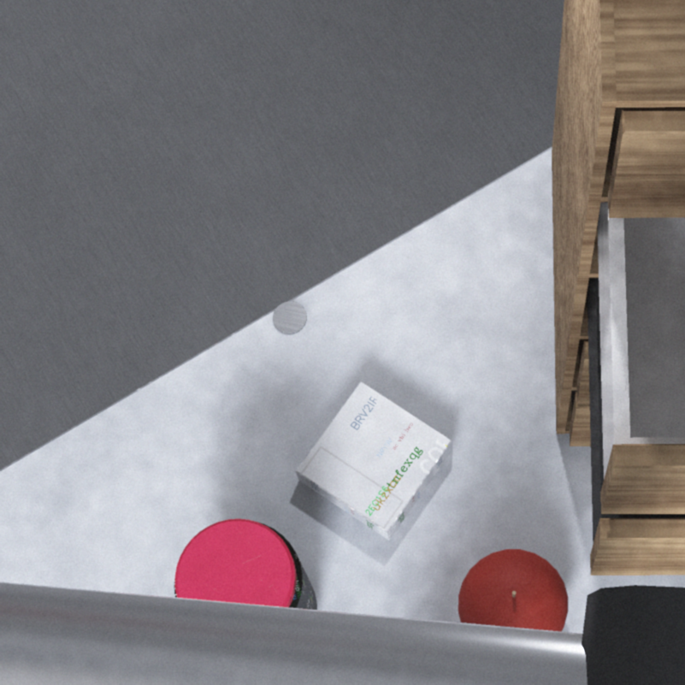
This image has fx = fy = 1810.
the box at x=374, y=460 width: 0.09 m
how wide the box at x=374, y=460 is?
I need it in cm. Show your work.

True size ≈ 9.0 cm (given)
Answer: 9.0 cm
